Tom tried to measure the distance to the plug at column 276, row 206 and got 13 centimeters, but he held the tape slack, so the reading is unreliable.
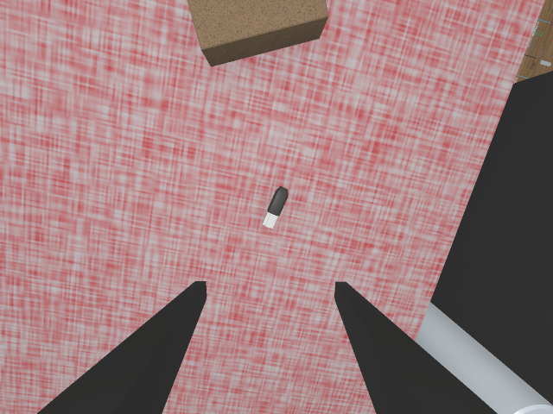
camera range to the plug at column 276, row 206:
23.1 centimeters
